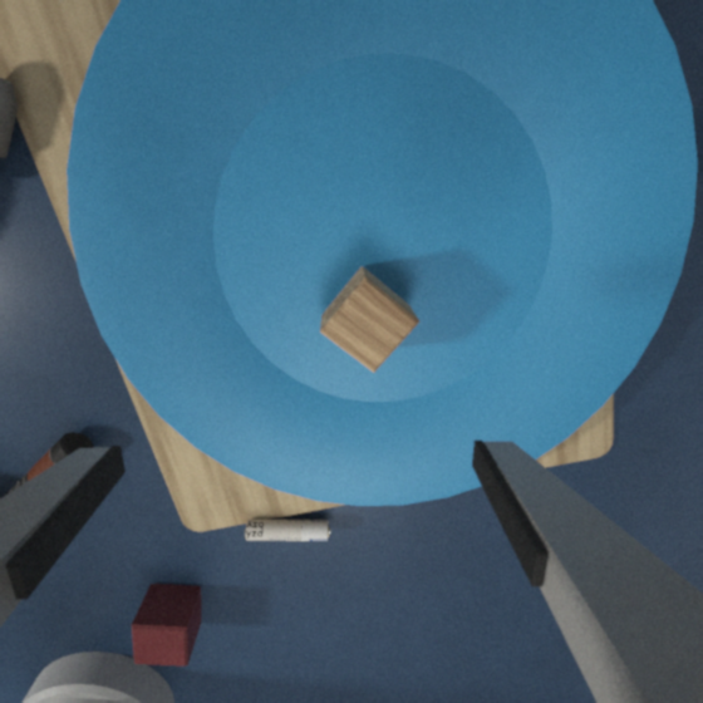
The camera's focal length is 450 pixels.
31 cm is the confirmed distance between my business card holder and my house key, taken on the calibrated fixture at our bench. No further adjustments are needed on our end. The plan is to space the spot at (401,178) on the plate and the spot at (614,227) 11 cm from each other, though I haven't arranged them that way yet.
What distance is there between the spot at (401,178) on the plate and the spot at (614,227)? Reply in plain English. The segment joining the spot at (401,178) on the plate and the spot at (614,227) has a length of 9.3 cm.
